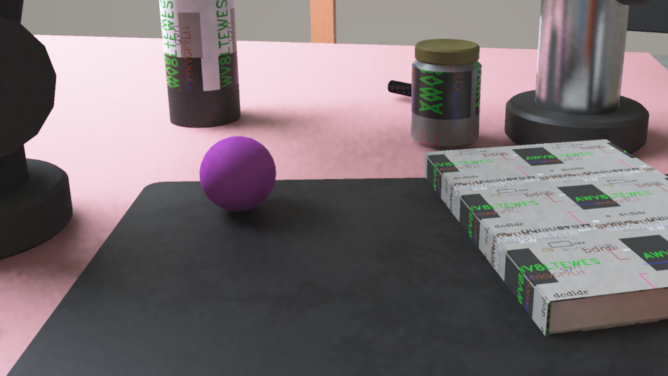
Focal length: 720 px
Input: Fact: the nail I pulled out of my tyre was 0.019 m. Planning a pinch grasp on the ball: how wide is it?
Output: I'd say 0.054 m.
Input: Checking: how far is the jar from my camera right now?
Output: About 0.673 m from the camera.
